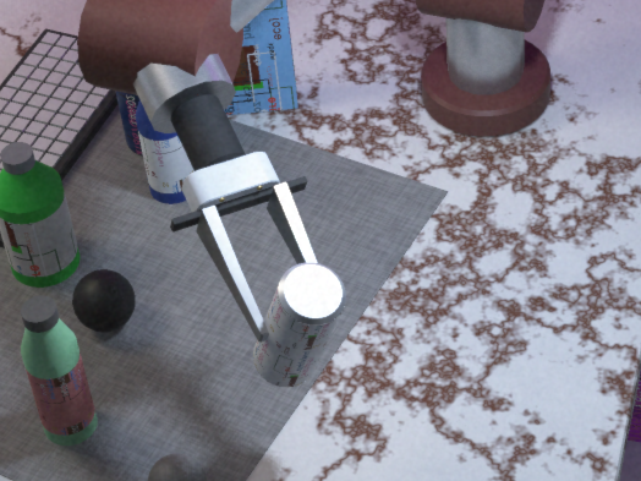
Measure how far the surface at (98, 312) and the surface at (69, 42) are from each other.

0.43 m

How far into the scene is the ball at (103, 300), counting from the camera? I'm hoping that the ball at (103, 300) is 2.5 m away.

1.64 m

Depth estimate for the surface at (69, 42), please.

1.96 m

